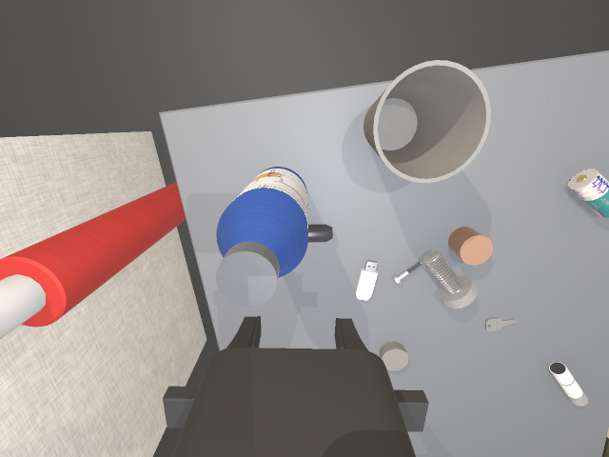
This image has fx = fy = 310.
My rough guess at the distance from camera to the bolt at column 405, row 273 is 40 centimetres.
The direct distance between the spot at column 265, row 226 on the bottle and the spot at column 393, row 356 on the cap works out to 29.1 centimetres.
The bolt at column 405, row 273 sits 35.6 centimetres from the camera.
